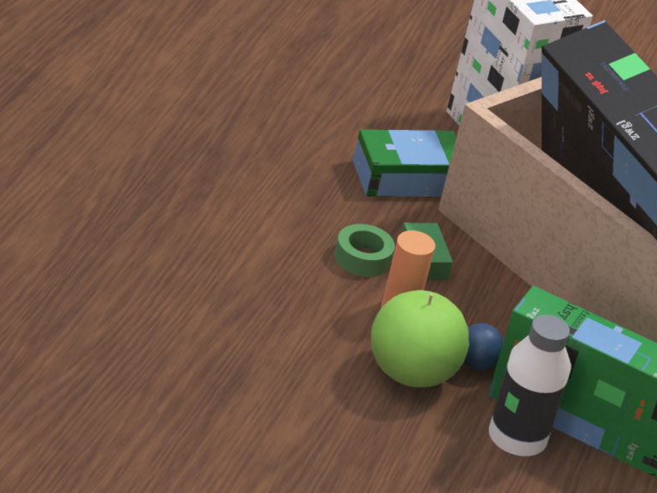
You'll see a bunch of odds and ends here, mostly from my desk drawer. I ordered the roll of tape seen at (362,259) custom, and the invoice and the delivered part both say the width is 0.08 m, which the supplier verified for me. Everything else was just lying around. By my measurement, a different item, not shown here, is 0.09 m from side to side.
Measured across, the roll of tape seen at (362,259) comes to 0.08 m.
